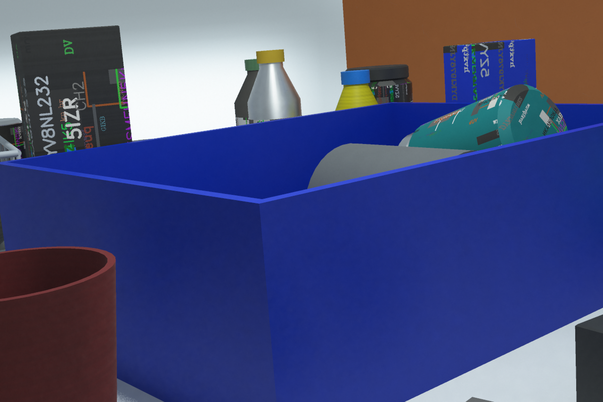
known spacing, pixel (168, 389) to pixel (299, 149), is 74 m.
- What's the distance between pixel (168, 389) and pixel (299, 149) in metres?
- 74 m can't be right. It looks like about 0.346 m.
